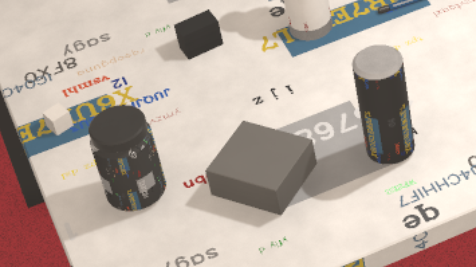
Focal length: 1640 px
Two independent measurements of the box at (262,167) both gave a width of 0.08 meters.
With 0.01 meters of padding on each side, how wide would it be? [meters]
0.1

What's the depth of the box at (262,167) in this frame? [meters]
1.44

